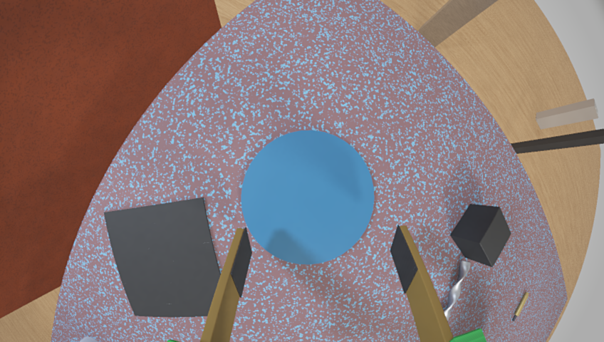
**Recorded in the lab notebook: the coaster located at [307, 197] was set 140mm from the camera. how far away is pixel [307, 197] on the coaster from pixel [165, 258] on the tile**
about 102mm

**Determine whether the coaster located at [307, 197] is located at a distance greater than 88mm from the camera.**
yes

